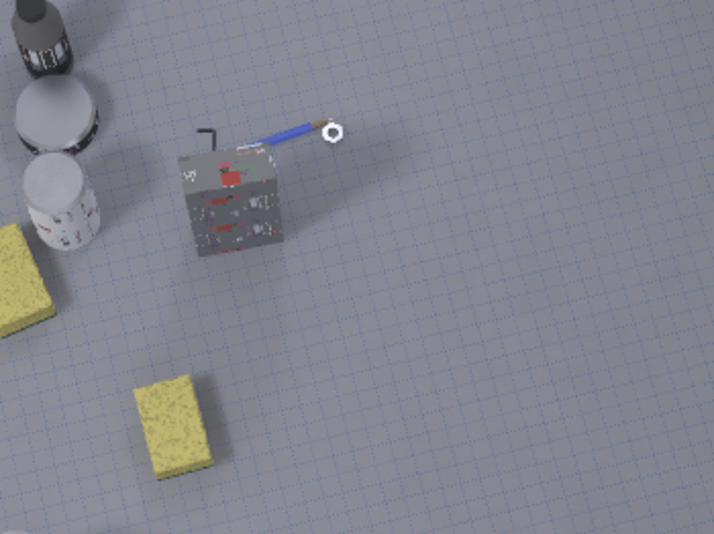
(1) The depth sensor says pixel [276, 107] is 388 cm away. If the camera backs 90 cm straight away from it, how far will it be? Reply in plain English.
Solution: That would be 478 cm.
